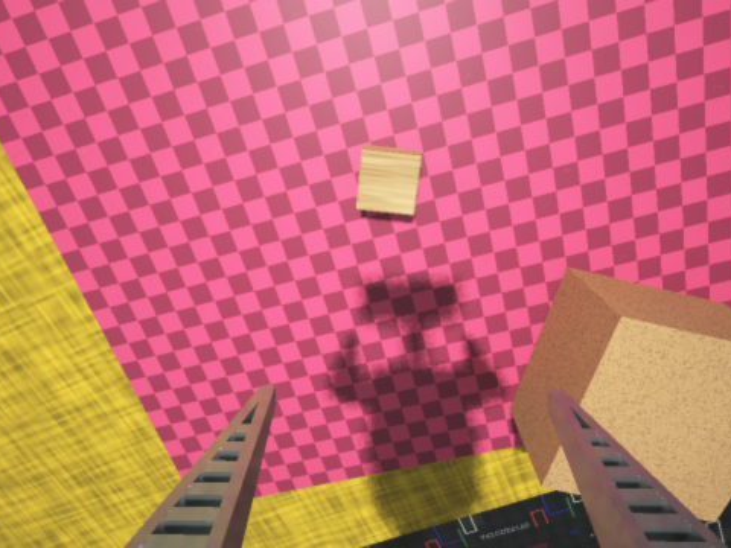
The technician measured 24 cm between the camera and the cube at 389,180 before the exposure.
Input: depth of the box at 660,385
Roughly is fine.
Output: That's 23 cm.
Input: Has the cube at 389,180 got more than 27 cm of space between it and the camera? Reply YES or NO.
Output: NO.
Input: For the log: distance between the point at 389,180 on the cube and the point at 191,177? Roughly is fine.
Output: I get 12 cm.
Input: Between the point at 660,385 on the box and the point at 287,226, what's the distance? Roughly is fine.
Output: 22 cm
